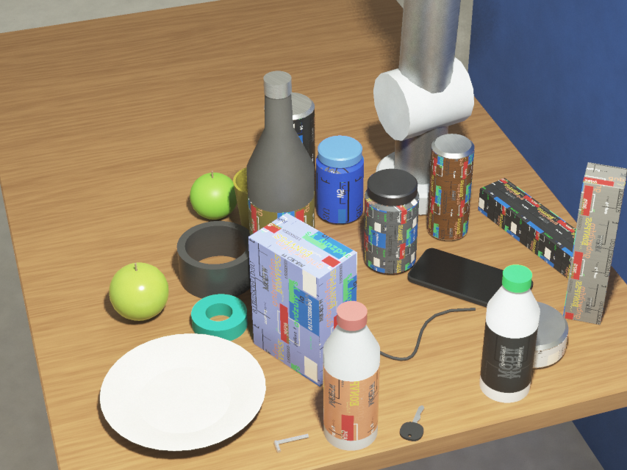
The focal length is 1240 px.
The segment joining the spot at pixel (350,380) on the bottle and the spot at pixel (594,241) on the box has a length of 34cm.
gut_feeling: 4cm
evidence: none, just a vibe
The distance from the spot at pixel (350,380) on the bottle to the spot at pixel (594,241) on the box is 34cm.
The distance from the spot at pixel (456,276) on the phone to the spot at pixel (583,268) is 17cm.
